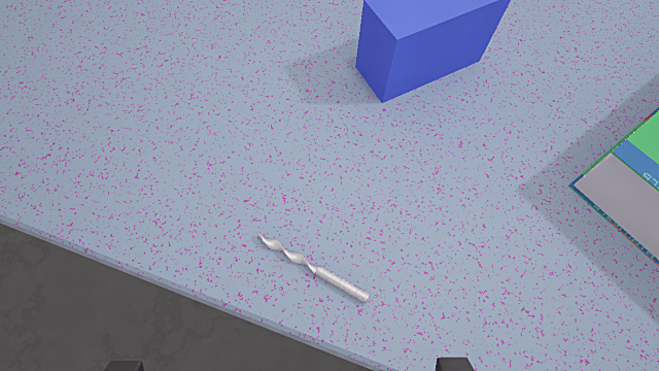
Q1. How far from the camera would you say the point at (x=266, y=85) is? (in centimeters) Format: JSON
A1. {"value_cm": 23.6}

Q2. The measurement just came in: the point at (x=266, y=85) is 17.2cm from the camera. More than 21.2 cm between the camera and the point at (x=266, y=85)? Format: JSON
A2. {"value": false}

